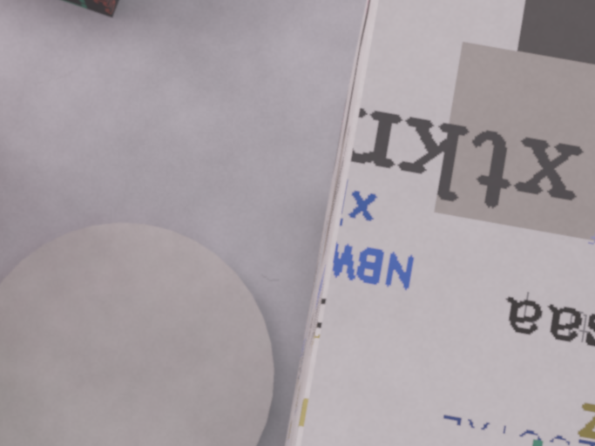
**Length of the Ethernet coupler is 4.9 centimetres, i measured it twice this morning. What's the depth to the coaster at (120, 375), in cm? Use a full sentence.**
The distance between the lens and the coaster at (120, 375) is 56.1 centimetres.

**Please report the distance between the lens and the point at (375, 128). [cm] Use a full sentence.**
In camera coordinates, the point at (375, 128) has a depth of 30.3 centimetres.

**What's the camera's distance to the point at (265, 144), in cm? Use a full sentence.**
The z-distance from the camera to the point at (265, 144) is 57.7 centimetres.

